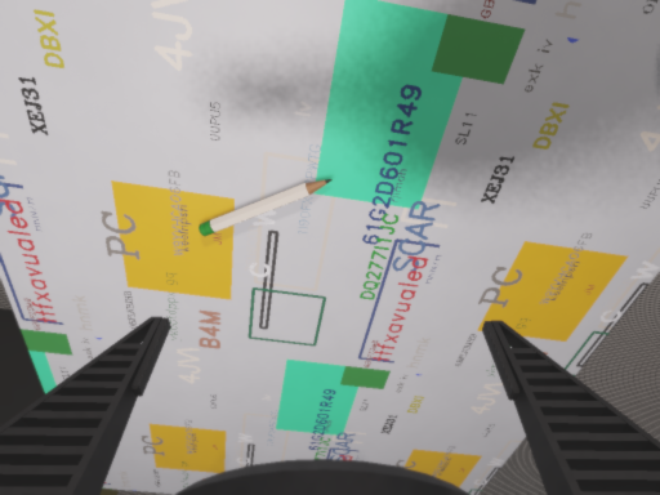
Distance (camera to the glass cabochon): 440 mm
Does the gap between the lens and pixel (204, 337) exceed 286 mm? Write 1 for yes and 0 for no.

1

